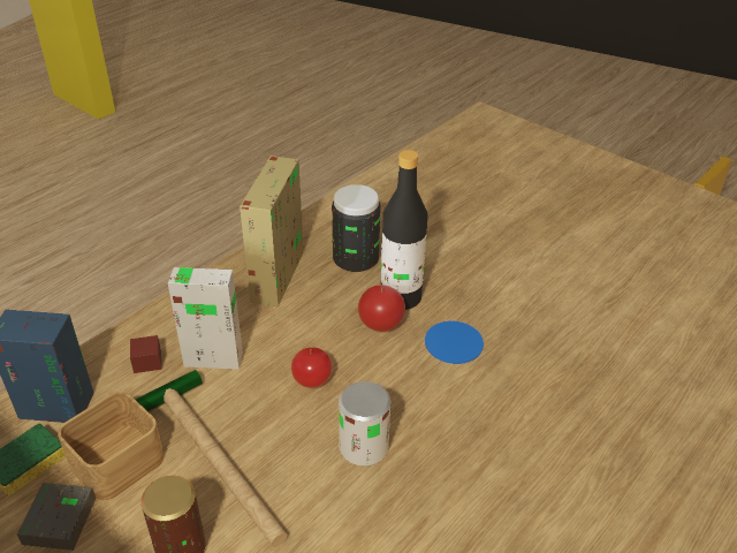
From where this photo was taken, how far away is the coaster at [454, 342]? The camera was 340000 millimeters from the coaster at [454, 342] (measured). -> Roughly 1366 millimeters. The 340000 millimeters figure must have the wrong number or unit.
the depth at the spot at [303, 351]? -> 1268 millimeters
